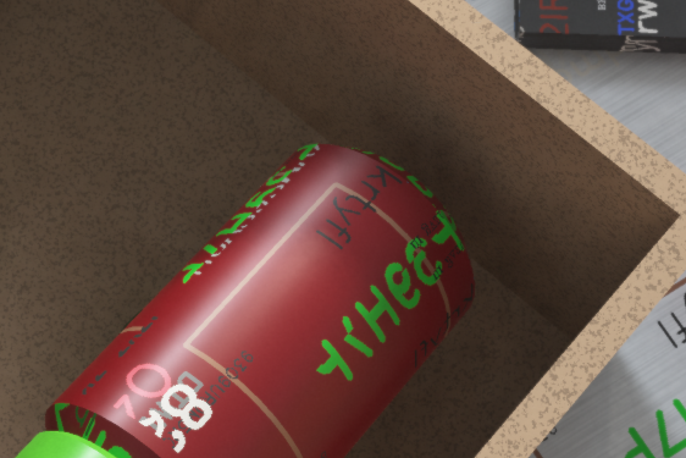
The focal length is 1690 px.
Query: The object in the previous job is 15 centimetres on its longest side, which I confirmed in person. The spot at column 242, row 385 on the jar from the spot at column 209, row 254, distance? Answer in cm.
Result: 4.2
